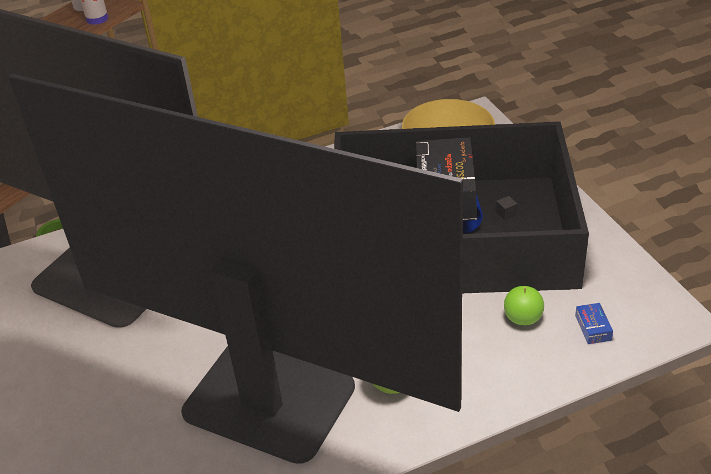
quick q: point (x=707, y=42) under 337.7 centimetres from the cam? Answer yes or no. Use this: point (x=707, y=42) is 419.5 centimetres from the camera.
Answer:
No
